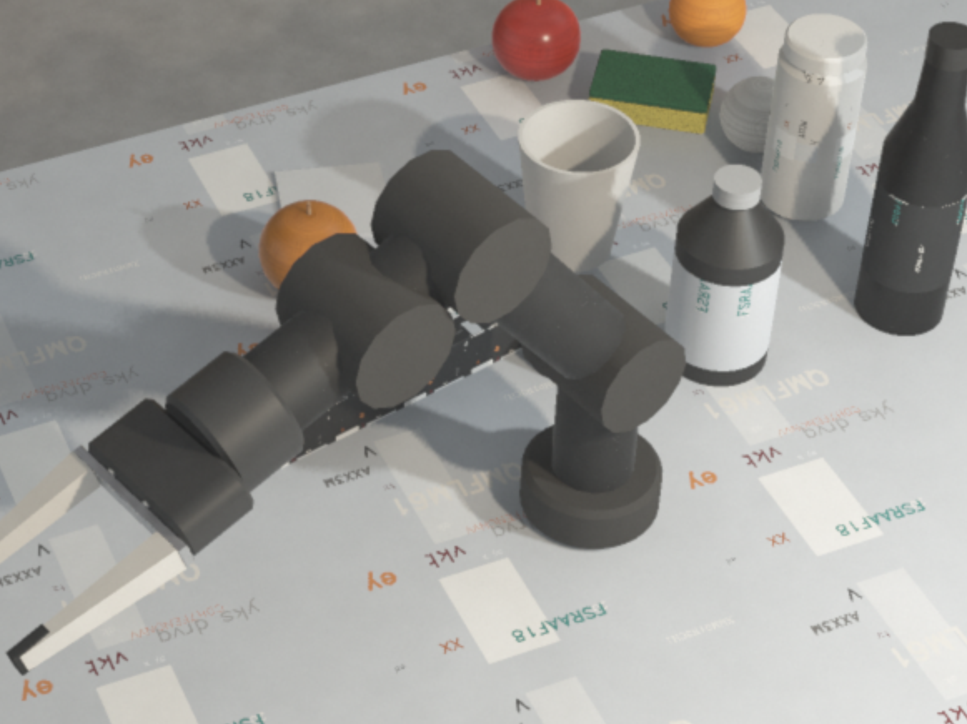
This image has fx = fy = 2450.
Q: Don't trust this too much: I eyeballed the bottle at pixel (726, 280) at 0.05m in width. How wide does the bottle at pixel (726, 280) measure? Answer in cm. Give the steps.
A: Distance from the camera: about 158.8 cm
Opposite edges: (673, 269), (777, 282)
Span in pixels = sqrt((777 - 673)^2 + (282 - 269)^2) = 105 px
Actual span = distance from the camera * span in pixels / focal length = 158.8 * 105 / 2450 = 6.8 cm
